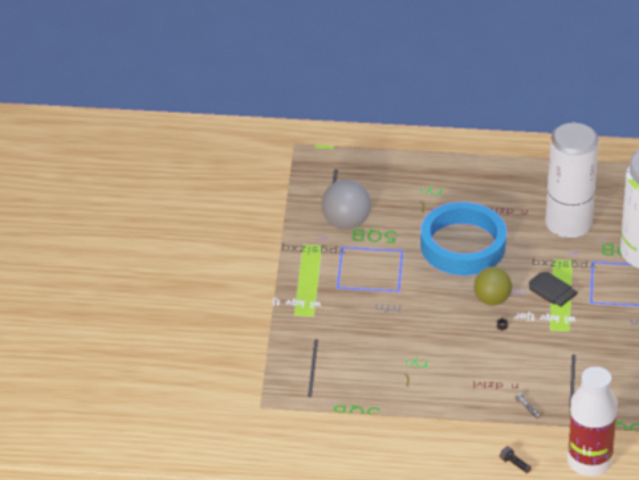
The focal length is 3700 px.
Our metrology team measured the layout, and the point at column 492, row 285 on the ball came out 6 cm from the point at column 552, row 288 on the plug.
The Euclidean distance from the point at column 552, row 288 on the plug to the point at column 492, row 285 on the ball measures 6 cm.
